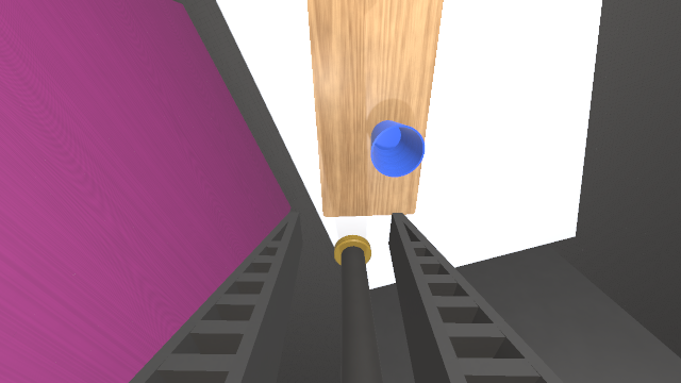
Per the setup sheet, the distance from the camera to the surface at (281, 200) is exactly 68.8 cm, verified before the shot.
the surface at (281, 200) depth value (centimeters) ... 68.8
